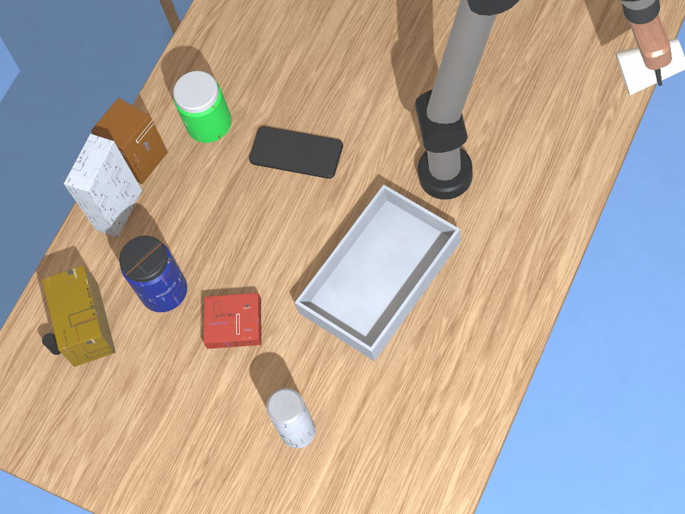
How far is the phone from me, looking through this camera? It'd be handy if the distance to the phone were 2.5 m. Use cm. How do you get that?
Actual size ≈ 14.5 cm
Endpoints: (253, 144), (338, 160)
Size in the image = √((338 - 253)² + (160 - 144)²) = 86 px
Focal length ≈ 1270 px
Depth = focal length × actual size / size in the image = 1270 × 14.5 / 86 = 214.1 cm
